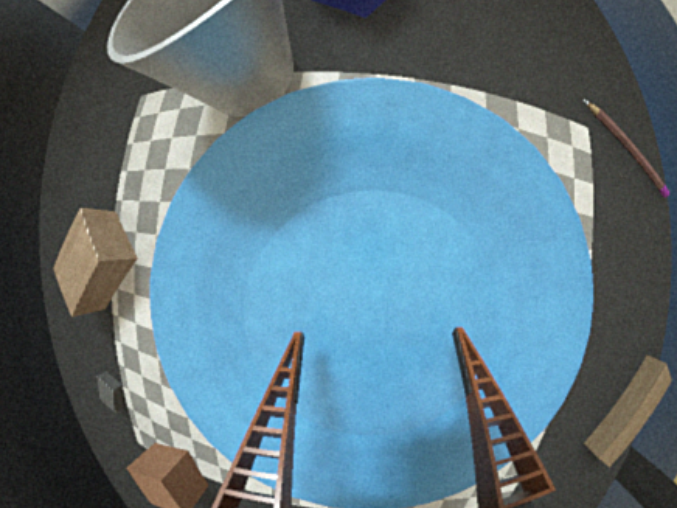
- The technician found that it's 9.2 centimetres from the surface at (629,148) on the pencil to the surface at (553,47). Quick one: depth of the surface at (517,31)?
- about 11.7 centimetres
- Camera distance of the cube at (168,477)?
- about 12.1 centimetres
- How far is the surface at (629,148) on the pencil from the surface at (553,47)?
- 9.2 centimetres
